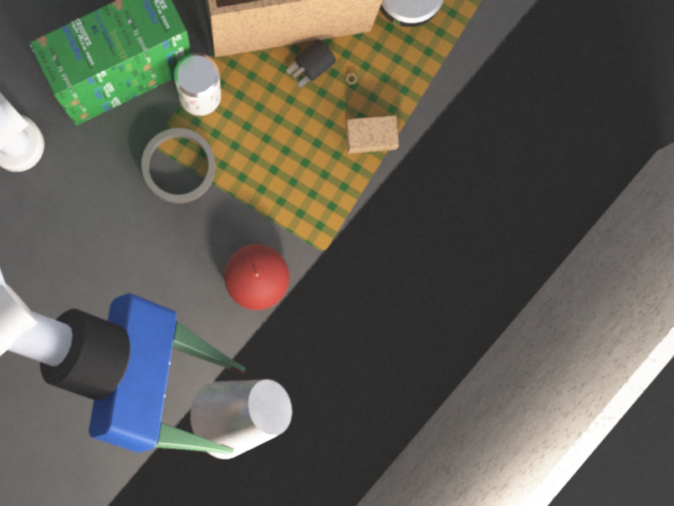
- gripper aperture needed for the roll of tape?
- Looks like 0.09 meters.
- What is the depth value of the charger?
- Maybe 1.8 meters.
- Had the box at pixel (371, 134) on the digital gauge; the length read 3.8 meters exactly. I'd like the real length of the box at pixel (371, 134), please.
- 3.8 meters can't be right. It looks like about 0.06 meters.
